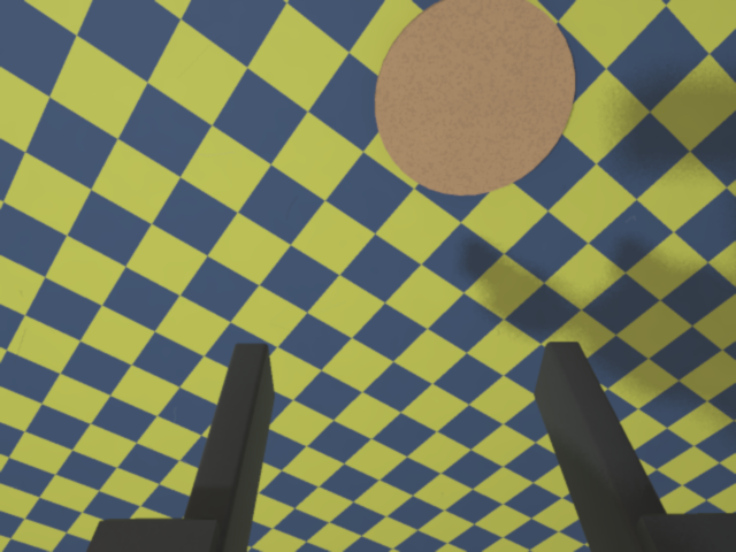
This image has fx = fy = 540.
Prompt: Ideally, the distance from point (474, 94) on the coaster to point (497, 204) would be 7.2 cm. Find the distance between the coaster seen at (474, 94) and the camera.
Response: Roughly 23.3 cm

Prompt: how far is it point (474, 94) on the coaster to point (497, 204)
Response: Roughly 5.7 cm

